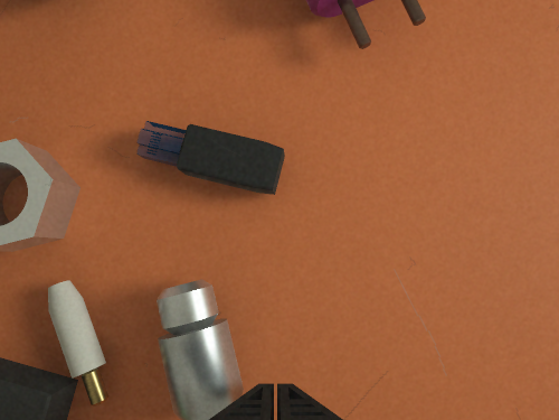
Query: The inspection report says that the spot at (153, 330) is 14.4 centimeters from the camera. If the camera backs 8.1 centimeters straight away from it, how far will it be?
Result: 22.5 centimeters
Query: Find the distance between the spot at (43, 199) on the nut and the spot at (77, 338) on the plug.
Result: 4.5 centimeters
